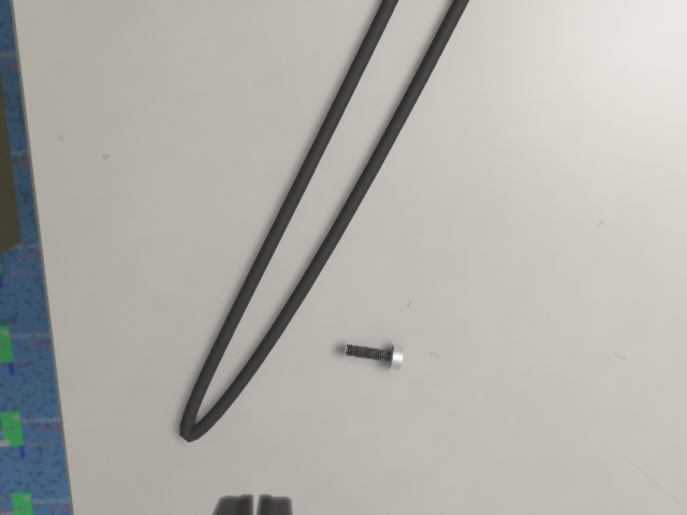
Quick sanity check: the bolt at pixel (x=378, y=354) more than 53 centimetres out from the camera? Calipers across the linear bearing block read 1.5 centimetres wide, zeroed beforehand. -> No
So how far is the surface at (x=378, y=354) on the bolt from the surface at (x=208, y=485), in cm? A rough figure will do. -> About 11 centimetres
